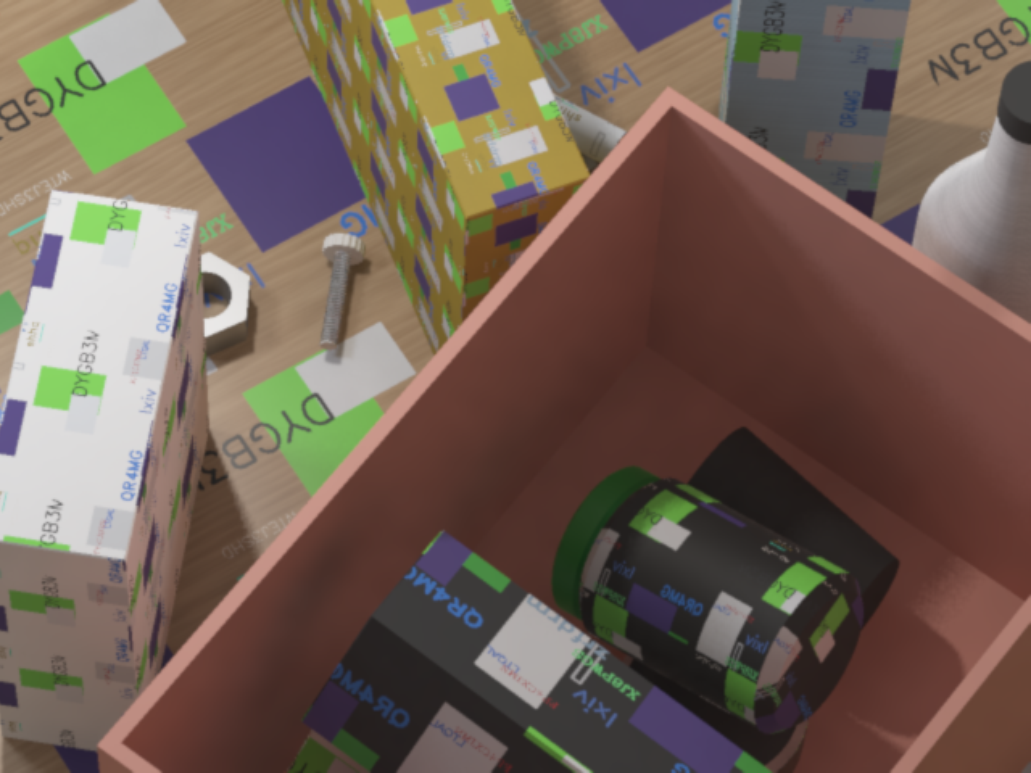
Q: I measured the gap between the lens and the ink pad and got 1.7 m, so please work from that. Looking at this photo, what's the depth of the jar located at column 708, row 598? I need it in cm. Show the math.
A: True span: about 13.3 cm
Endpoints: (570, 519), (844, 674)
Span in the image = sqrt((844 - 570)^2 + (674 - 519)^2) = 315 px
Focal length: about 5440 px
Depth = focal length * true span / span in the image = 5440 * 13.3 / 315 = 229.7 cm
